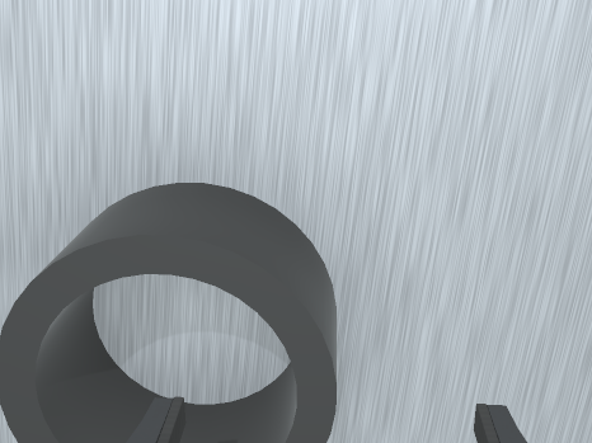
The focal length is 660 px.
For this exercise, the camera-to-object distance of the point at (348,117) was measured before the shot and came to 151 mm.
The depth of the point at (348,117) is 151 mm.
